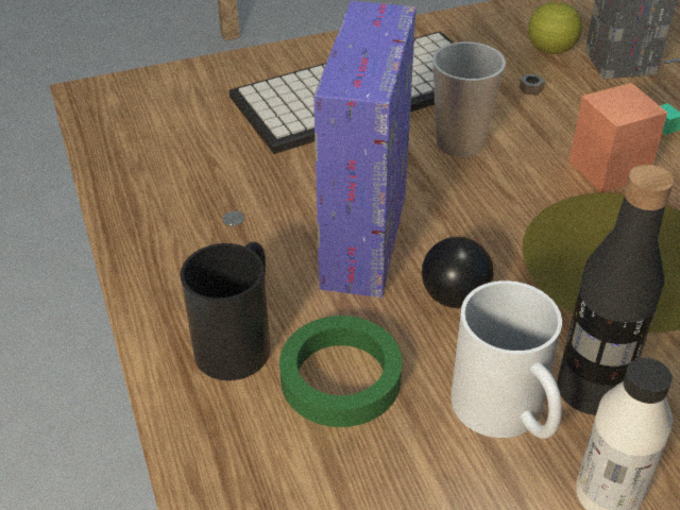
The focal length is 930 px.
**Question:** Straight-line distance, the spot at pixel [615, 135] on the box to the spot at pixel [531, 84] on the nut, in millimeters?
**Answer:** Around 208 millimetres.

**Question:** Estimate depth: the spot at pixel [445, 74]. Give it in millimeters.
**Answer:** Roughly 977 millimetres from the viewpoint.

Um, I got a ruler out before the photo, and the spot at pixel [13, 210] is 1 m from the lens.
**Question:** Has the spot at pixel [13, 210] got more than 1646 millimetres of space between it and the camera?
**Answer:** no

